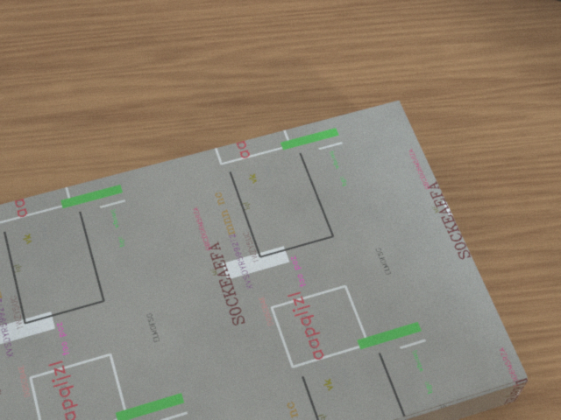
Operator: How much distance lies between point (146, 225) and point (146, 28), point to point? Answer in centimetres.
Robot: 12.1
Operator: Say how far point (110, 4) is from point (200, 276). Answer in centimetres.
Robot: 16.4
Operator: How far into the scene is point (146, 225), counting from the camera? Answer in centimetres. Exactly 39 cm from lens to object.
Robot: 39
